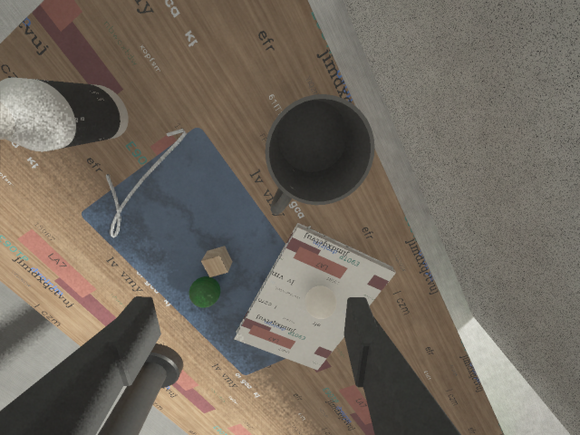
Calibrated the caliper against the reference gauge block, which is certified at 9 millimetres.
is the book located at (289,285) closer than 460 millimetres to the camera yep
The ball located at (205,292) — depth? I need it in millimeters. 353 millimetres
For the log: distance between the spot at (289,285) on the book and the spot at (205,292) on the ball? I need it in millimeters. 115 millimetres
